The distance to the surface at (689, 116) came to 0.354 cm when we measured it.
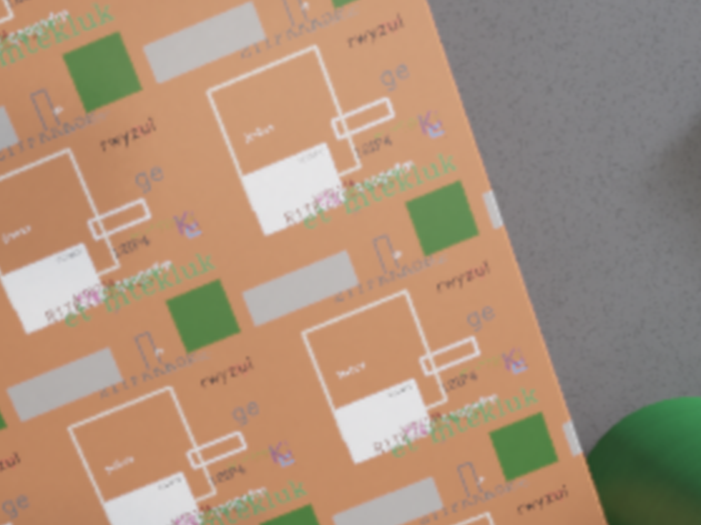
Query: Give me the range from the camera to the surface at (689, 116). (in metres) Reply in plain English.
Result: That 0.354 cm doesn't fit this picture. I'd estimate 0.354 m.
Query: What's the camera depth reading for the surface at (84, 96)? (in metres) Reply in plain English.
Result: The camera is 0.276 m from the surface at (84, 96).
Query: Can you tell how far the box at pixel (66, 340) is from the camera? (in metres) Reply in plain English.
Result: Looks like 0.283 m.
